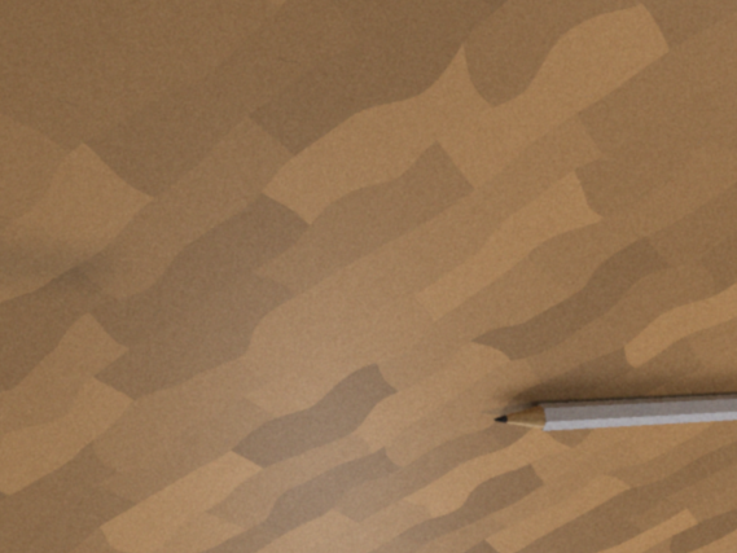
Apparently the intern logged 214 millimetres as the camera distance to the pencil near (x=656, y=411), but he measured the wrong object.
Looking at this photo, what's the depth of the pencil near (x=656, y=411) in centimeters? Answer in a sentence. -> Its depth is about 28.8 centimetres.
